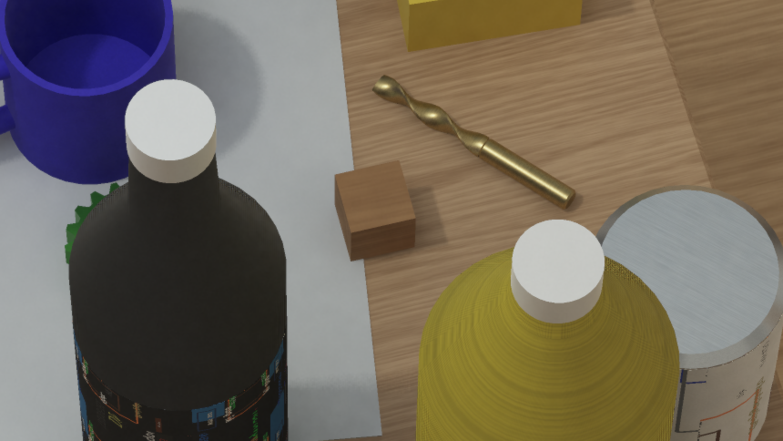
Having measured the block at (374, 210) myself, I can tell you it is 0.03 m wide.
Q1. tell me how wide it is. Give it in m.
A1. 0.03

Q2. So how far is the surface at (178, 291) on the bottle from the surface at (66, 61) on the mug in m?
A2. 0.32

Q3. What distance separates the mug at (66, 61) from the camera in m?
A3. 2.35

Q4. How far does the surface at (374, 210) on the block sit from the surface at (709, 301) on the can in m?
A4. 0.18

